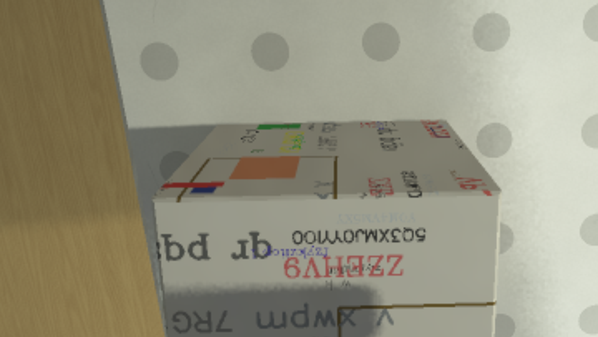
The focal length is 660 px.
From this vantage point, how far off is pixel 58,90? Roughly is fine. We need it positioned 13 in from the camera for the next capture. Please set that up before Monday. 33 in
